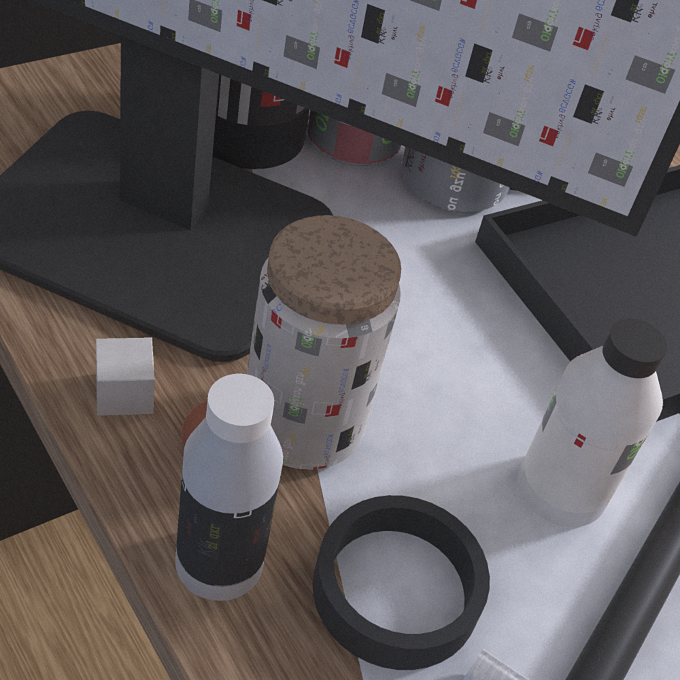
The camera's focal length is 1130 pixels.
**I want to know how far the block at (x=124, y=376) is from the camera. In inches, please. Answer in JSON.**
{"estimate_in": 25.5}

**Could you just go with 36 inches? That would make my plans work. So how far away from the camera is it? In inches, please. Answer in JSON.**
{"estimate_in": 25.5}

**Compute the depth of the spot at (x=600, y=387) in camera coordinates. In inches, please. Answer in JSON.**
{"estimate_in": 23.3}

